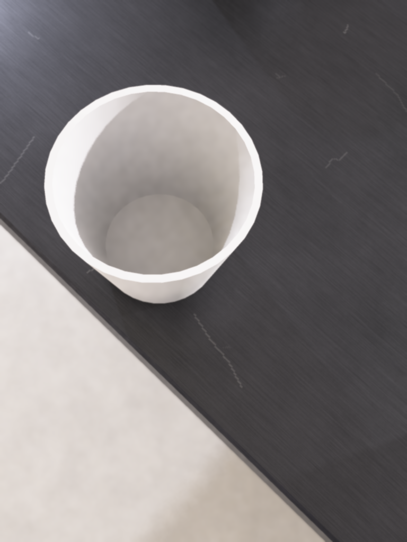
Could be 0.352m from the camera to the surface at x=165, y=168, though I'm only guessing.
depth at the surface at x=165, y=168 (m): 0.308
